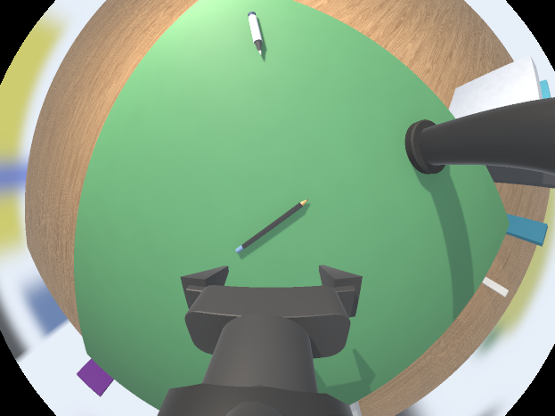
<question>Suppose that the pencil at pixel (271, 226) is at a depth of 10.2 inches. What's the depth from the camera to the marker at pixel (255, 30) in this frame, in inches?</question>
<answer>about 8.2 inches</answer>
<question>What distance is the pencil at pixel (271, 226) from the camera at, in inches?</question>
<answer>10.2 inches</answer>
